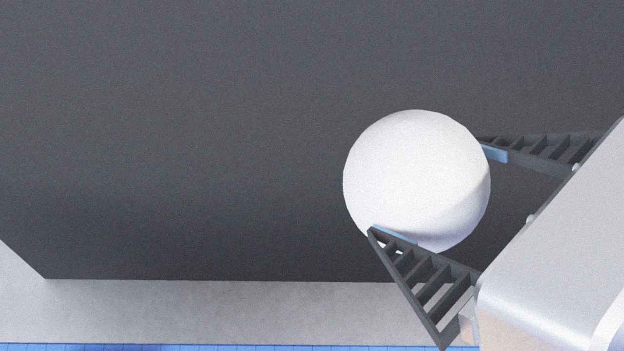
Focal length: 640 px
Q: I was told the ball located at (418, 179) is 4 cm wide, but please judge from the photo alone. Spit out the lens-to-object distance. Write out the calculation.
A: True size ≈ 6.3 cm
Edges: (346, 160), (489, 195)
Size in the image = √((489 − 346)² + (195 − 160)²) = 147 px
Distance = focal length × true size ÷ size in the image = 640 × 6.3 ÷ 147 = 27.4 cm
